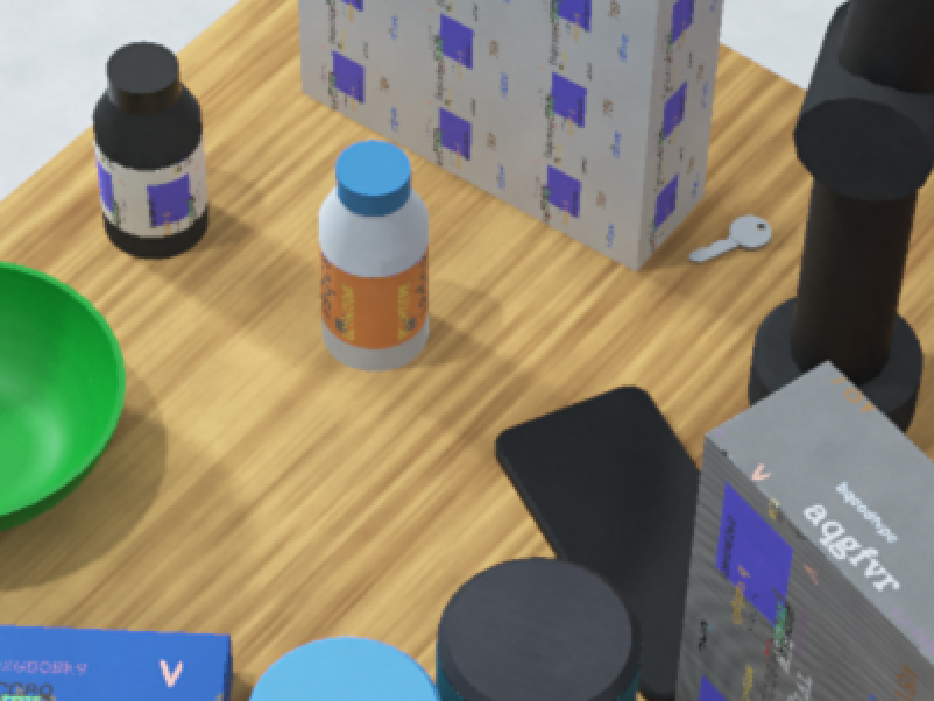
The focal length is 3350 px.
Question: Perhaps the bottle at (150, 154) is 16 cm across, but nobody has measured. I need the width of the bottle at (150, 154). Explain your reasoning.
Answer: Distance ≈ 139.7 cm
Endpoints: (95, 155), (204, 146)
Apparent size = √((204 - 95)² + (155 - 146)²) = 109 px
True size = distance · apparent size / focal length = 139.7 · 109 / 3350 = 4.5 cm
